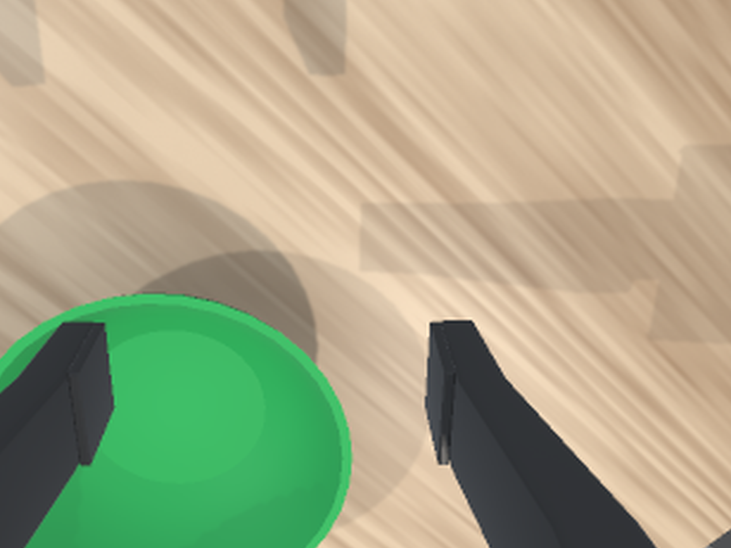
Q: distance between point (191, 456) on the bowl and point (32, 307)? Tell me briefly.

From point (191, 456) on the bowl to point (32, 307) it is 74 mm.

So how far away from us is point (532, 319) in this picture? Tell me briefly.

The camera is separated from point (532, 319) by 262 mm.

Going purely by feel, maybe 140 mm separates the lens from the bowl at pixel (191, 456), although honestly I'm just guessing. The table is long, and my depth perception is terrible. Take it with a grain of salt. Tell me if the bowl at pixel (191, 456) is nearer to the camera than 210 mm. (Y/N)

N

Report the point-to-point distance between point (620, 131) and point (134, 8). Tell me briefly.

Taking depth into account, point (620, 131) and point (134, 8) are 148 mm apart.

